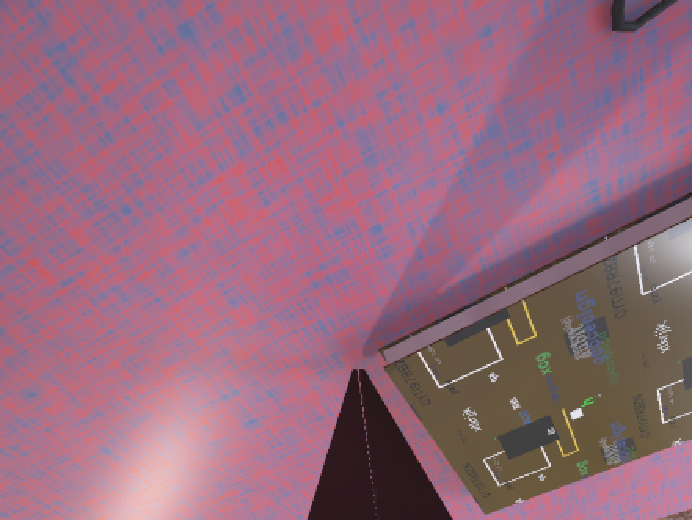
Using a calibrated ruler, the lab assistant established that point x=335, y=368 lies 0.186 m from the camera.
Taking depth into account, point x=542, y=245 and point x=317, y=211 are 0.126 m apart.
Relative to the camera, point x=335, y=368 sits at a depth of 0.186 m.
